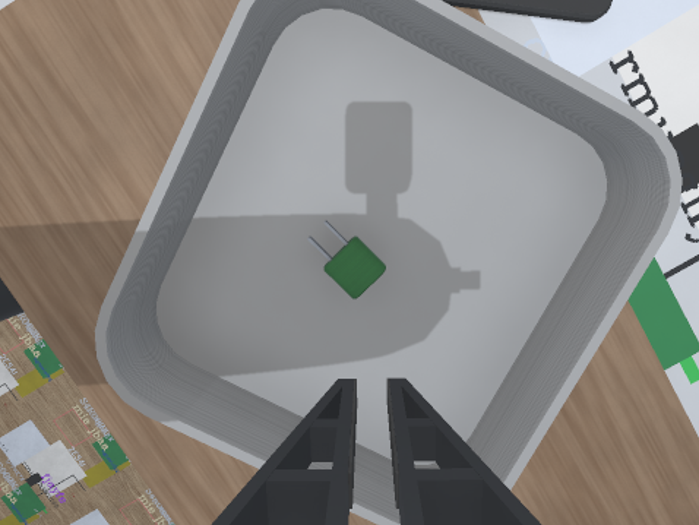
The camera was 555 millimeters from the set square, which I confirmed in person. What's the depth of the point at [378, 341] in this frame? About 248 millimeters
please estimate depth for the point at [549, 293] About 240 millimeters
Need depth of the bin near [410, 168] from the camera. About 228 millimeters
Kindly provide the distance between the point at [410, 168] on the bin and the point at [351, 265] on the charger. About 64 millimeters
